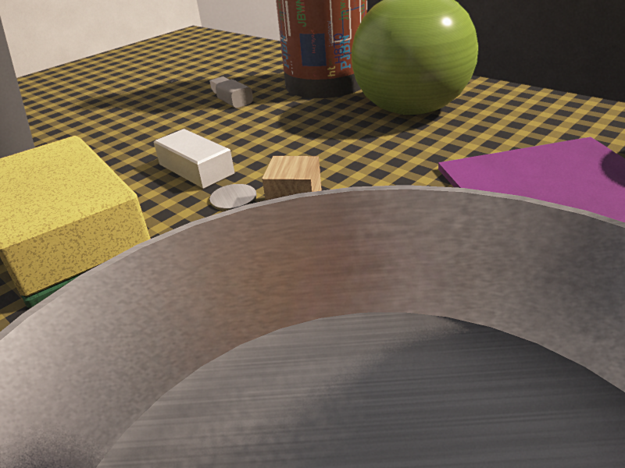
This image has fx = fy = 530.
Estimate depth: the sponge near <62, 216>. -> 223 mm.
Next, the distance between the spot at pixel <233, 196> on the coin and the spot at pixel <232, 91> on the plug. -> 140 mm.
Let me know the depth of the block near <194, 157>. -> 298 mm.
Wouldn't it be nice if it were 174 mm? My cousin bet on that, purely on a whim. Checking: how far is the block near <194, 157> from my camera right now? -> 298 mm.
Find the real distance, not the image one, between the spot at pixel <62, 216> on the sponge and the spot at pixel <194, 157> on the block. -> 92 mm.
